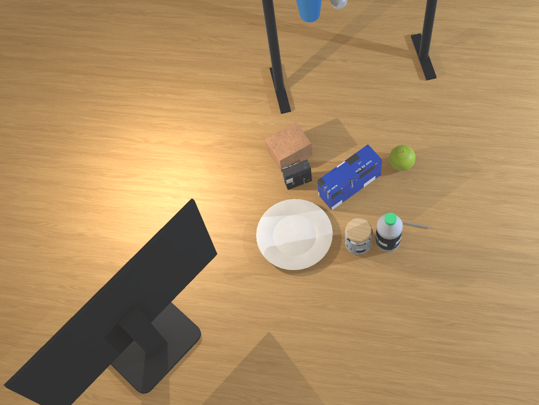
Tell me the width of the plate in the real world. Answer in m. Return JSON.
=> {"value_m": 0.2}
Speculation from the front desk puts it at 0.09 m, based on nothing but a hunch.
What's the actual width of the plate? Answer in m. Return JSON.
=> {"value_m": 0.2}
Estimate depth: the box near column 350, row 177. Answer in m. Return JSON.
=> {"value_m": 2.06}
